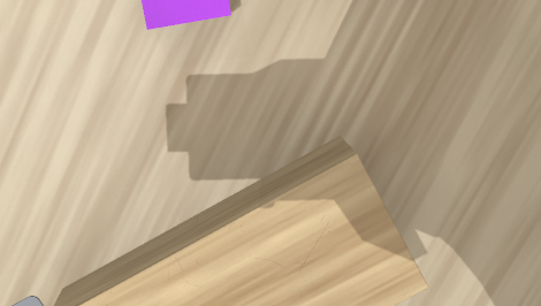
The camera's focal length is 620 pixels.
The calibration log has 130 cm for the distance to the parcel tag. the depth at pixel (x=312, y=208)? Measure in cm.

about 22 cm

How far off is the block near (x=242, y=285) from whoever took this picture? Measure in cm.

about 23 cm

